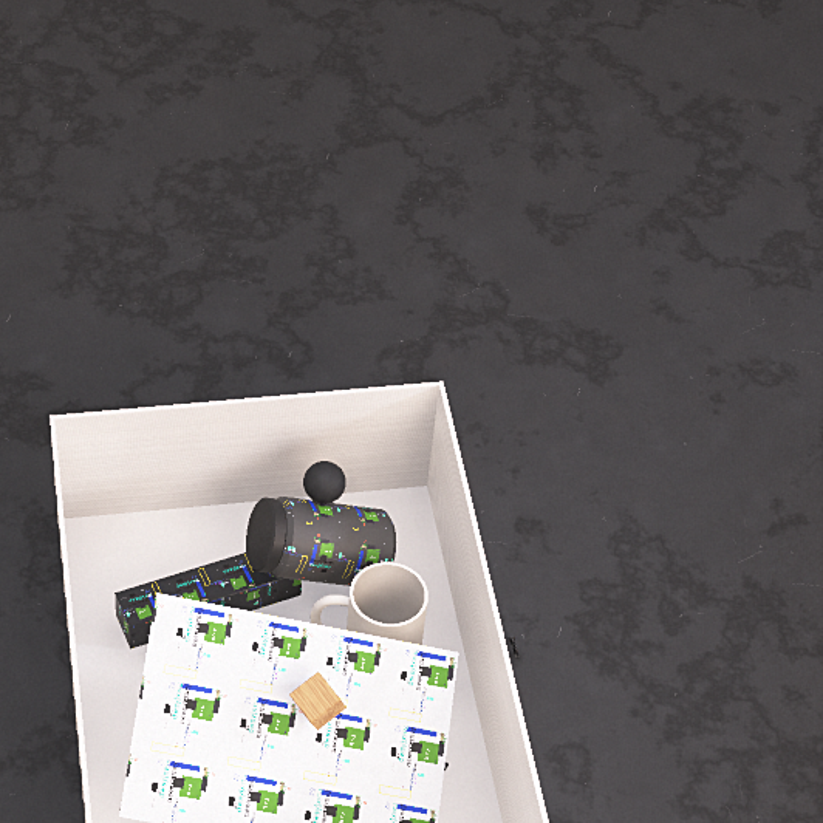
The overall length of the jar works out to 0.15 m.
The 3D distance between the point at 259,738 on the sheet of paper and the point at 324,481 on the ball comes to 0.28 m.
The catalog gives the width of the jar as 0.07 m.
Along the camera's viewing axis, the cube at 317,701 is 1.94 m out.
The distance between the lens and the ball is 2.1 m.
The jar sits 2.09 m from the camera.
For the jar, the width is 0.07 m.
